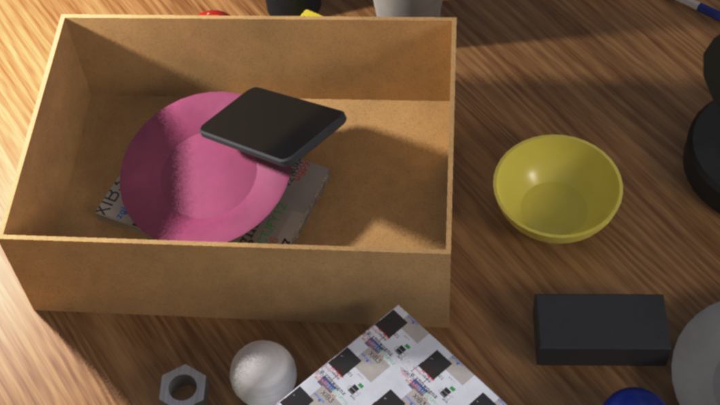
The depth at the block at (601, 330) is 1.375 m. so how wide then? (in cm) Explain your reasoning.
Depth = 137.5 cm, as given
Edge pixels: (602, 294), (602, 365)
Apparent size = 365 - 294 = 71 px
Focal length ≈ 1220 px
True size = depth * apparent size / focal length = 137.5 * 71 / 1220 = 8.0 cm
